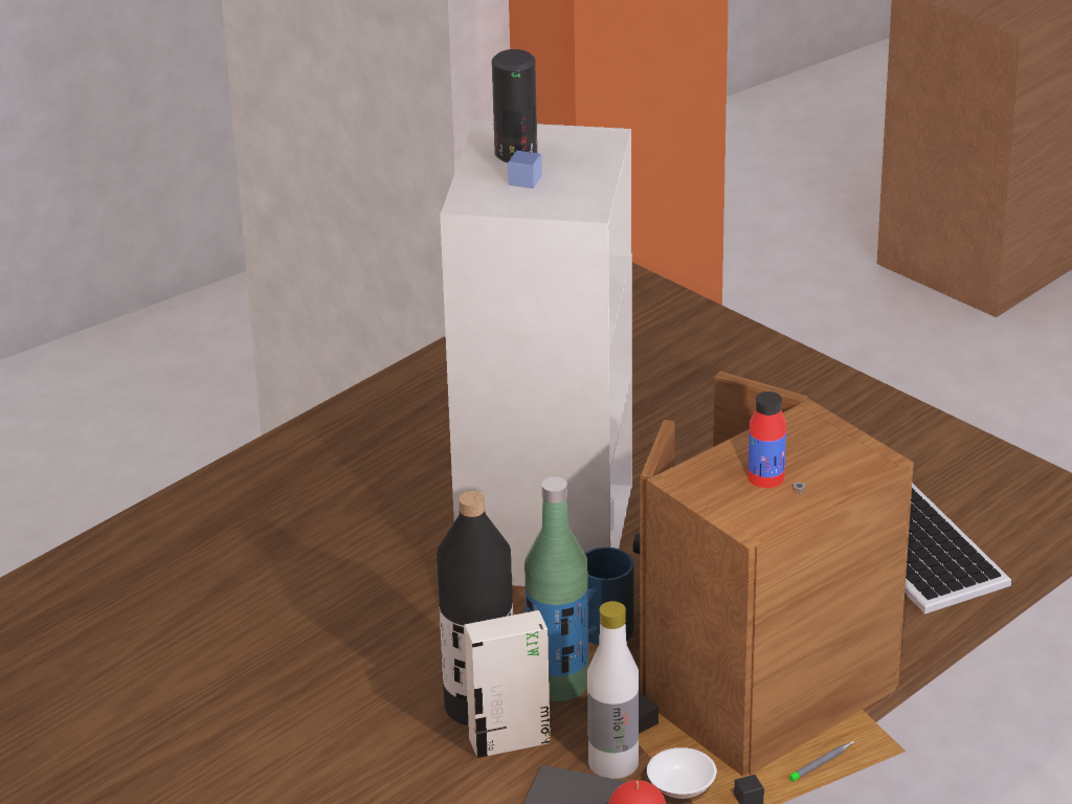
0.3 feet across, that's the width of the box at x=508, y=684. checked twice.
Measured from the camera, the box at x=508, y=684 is 9.9 feet away.
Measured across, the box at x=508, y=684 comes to 0.3 feet.
